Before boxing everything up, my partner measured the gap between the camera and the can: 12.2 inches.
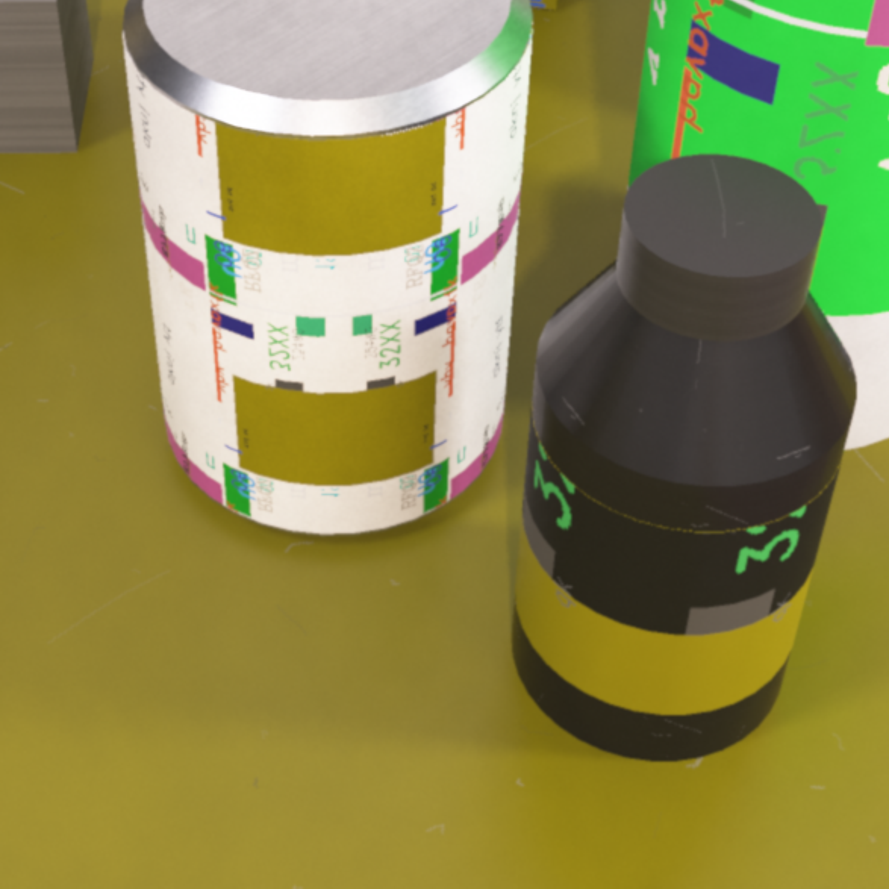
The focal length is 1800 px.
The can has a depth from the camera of 12.2 inches.
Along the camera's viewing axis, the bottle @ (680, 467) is 11.1 inches out.
